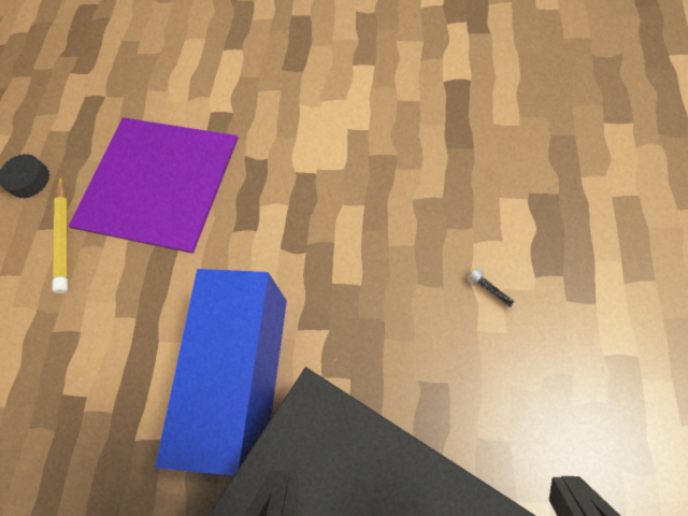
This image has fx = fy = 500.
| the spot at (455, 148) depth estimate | 375 millimeters |
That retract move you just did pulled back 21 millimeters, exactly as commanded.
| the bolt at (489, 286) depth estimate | 323 millimeters |
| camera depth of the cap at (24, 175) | 389 millimeters |
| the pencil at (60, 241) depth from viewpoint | 367 millimeters |
